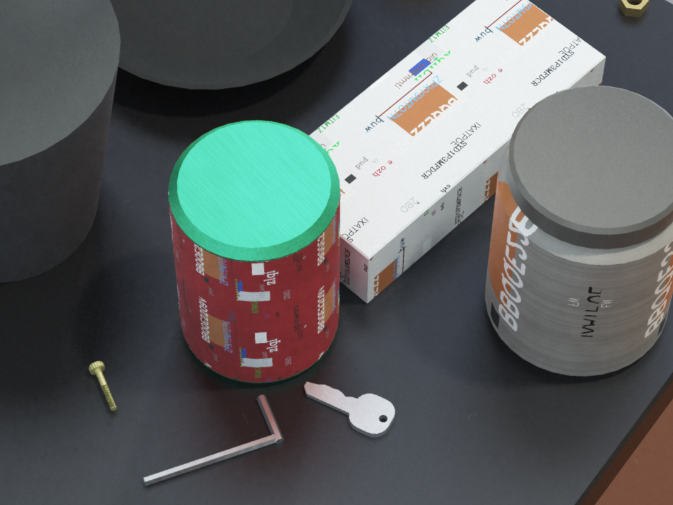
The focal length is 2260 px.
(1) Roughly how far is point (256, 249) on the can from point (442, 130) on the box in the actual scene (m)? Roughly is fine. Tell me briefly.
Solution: Straight line: 0.16 m.
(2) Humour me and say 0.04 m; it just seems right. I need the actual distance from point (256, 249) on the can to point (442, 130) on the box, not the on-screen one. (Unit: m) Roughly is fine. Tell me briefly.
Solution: Just about 0.16 m.
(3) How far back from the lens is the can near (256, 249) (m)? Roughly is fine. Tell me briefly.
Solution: I'd estimate 0.95 m.
